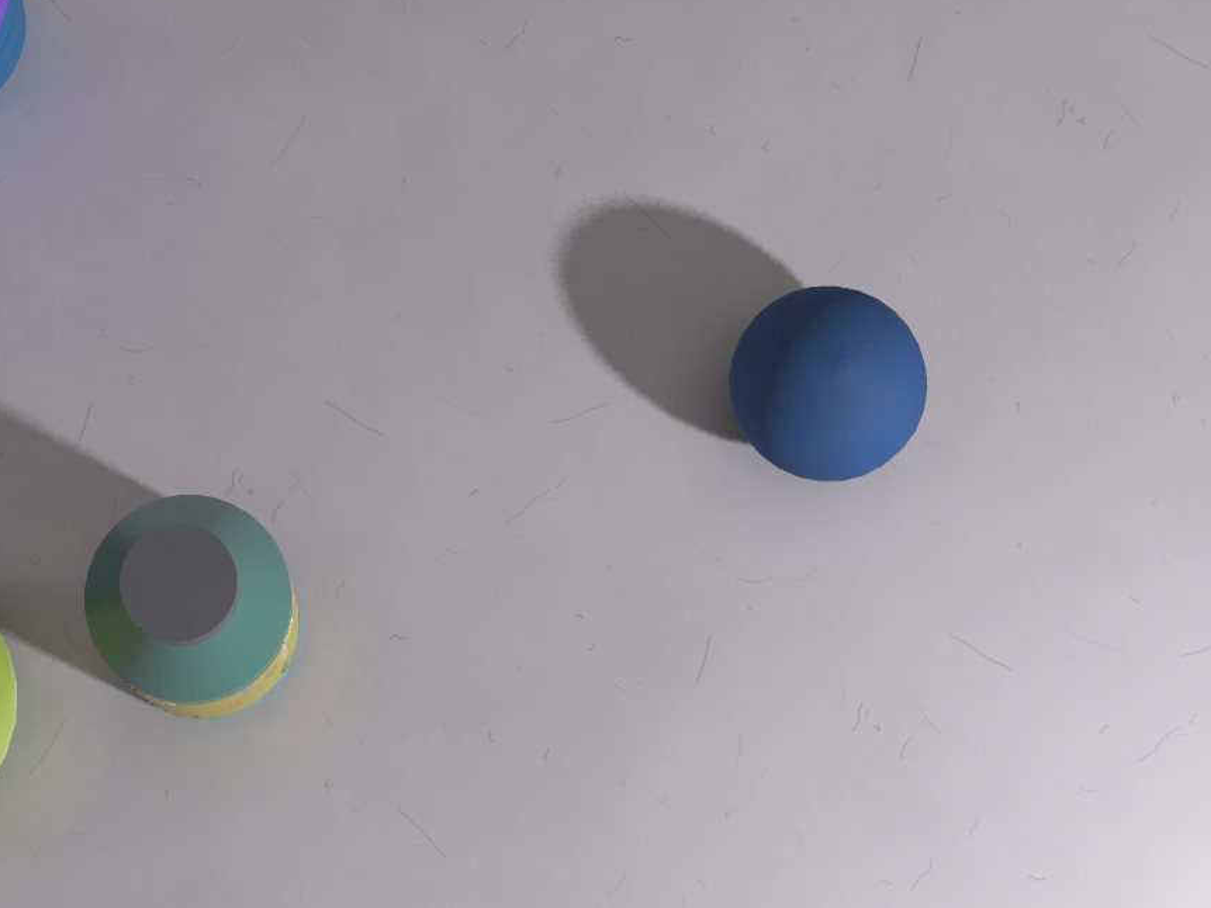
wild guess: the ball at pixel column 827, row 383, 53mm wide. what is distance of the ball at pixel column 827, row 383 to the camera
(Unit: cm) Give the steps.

Actual size: about 5.5 cm
Opposite edges: (729, 383), (926, 383)
Size in pixels = 926 - 729 = 197 px
Focal length: about 2840 px
Distance from the camera = focal length * actual size / size in pixels = 2840 * 5.5 / 197 = 79.3 cm
